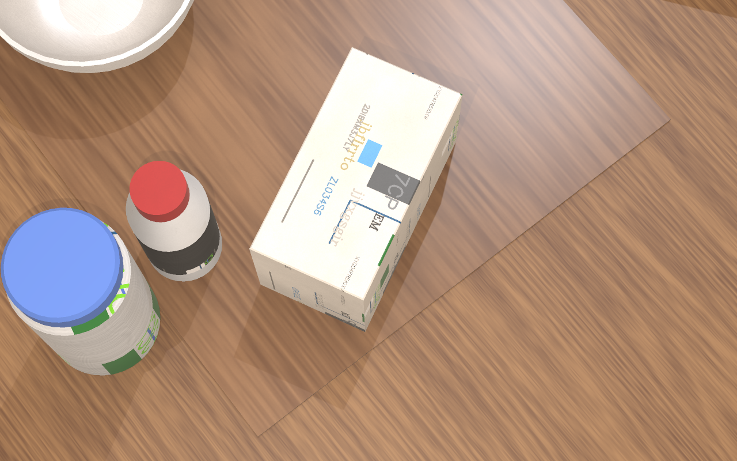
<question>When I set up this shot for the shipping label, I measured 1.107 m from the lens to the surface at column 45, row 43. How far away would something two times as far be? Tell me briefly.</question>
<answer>That comes to 2.214 m.</answer>
